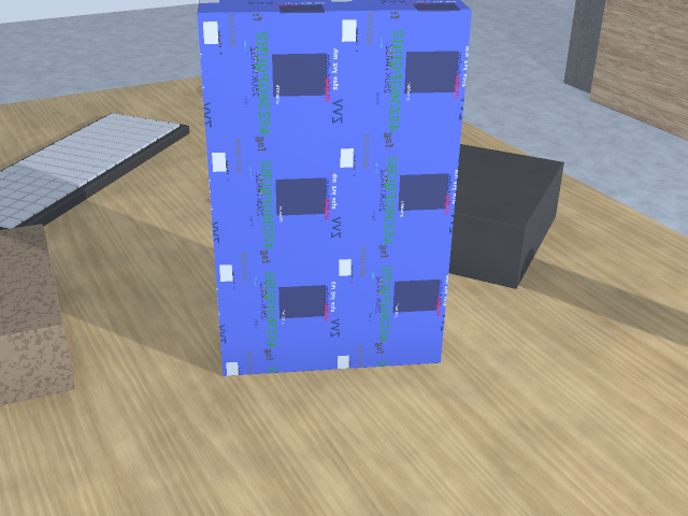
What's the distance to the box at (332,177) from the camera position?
0.612 metres
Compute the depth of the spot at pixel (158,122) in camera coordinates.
1.161 metres
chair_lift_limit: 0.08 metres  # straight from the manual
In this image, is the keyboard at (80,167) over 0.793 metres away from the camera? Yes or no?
yes
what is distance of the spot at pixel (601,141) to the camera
3.308 metres
